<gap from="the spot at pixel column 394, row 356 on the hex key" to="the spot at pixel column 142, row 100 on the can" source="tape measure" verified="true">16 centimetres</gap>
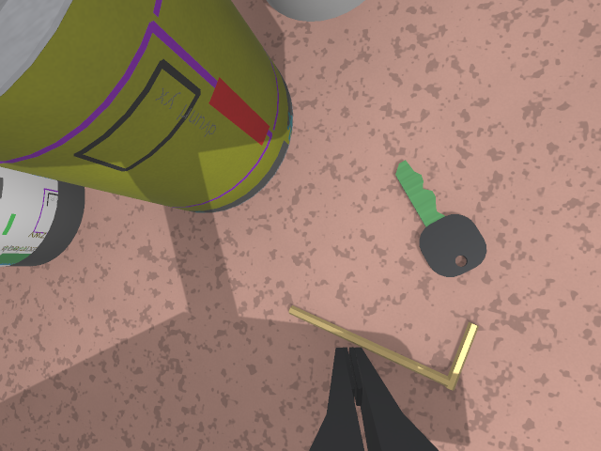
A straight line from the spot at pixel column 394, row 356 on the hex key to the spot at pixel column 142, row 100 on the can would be 16 centimetres long.
